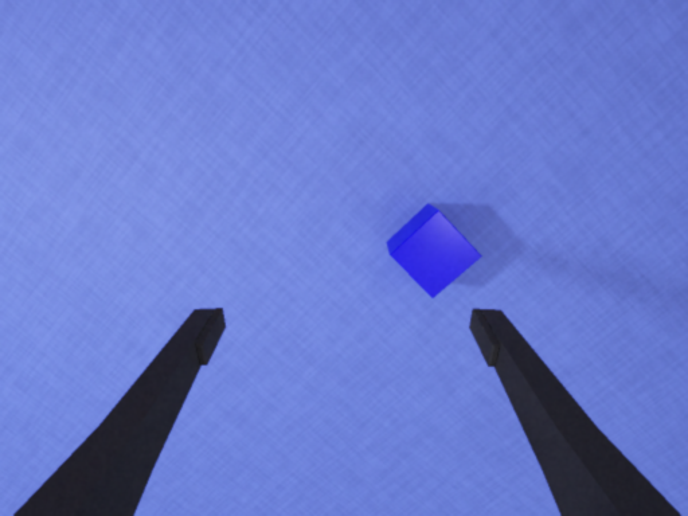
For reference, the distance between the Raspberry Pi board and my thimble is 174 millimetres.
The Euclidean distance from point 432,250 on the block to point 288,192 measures 103 millimetres.
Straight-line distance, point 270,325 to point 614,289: 242 millimetres.
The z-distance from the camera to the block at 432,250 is 214 millimetres.
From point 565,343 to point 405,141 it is 182 millimetres.
